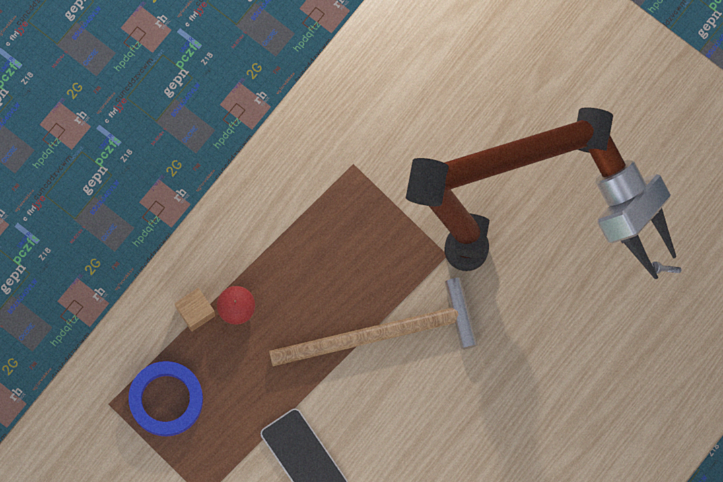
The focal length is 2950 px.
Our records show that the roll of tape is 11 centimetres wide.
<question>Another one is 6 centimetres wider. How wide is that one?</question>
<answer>17 centimetres</answer>
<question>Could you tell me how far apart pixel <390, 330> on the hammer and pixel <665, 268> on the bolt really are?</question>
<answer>about 43 centimetres</answer>
